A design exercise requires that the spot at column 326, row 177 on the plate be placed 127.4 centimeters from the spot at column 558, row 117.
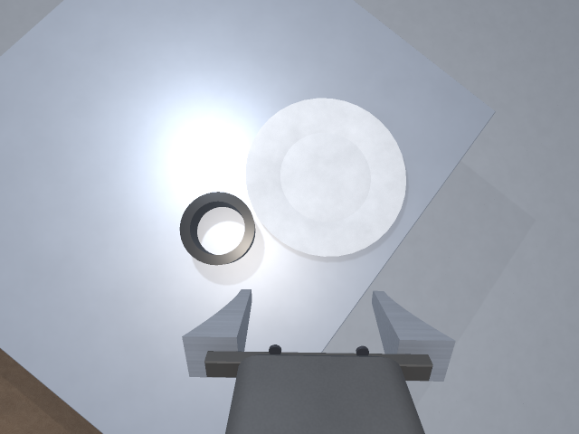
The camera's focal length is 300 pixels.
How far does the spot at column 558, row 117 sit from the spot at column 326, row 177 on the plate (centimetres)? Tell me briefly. 159.4 centimeters
